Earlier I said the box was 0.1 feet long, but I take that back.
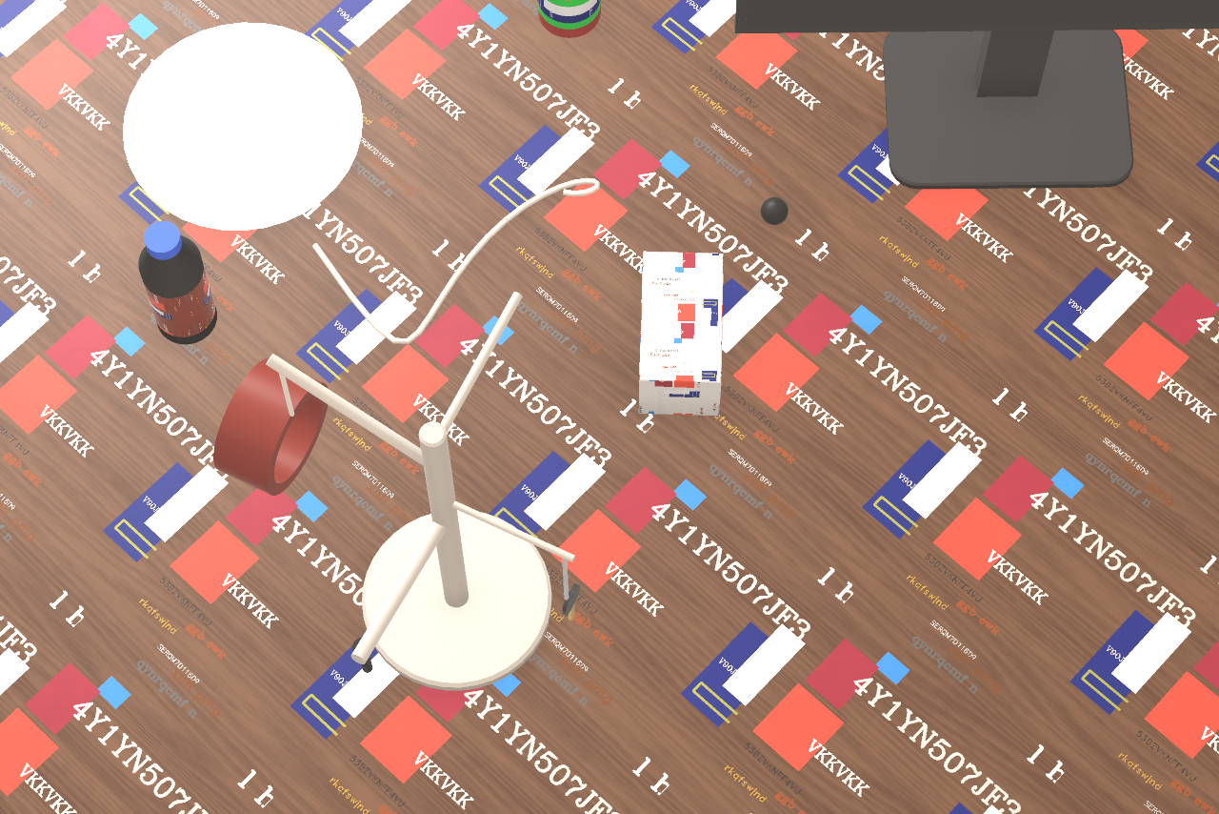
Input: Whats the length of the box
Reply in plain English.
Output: It measures roughly 0.5 feet.
